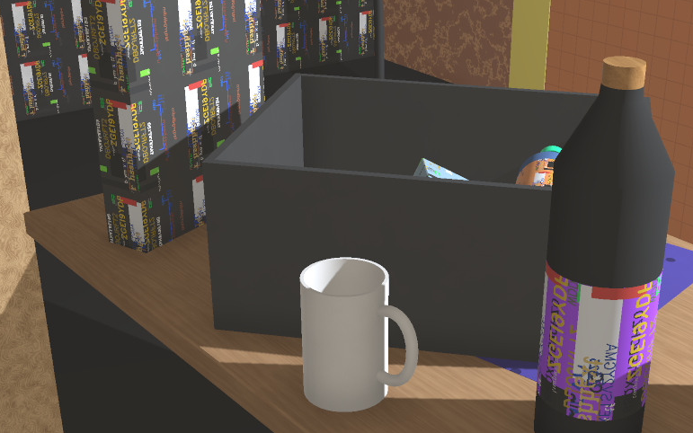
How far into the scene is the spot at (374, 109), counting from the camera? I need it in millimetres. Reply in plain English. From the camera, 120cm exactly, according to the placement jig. Along the camera's viewing axis, the spot at (374, 109) is 1200mm out.
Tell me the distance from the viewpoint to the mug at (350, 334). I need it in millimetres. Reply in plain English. The depth of the mug at (350, 334) is 852mm.
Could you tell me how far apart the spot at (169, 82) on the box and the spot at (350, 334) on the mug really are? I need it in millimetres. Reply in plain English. The 3D distance between the spot at (169, 82) on the box and the spot at (350, 334) on the mug comes to 425mm.
